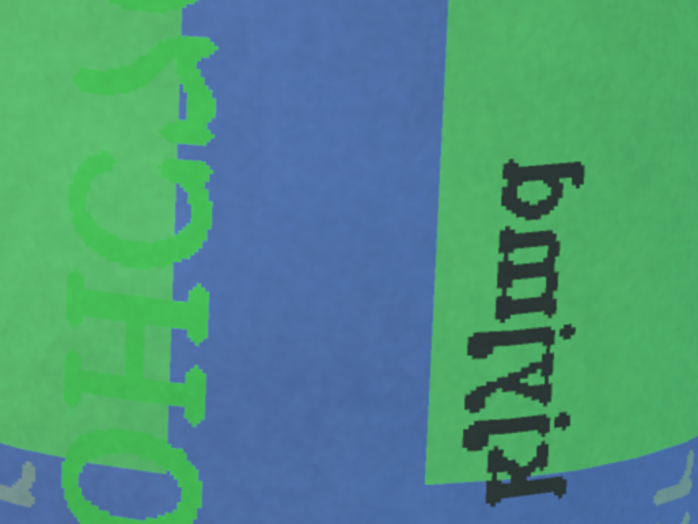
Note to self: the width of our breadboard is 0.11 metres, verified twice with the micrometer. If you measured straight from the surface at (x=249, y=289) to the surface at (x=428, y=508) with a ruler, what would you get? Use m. around 0.022 metres
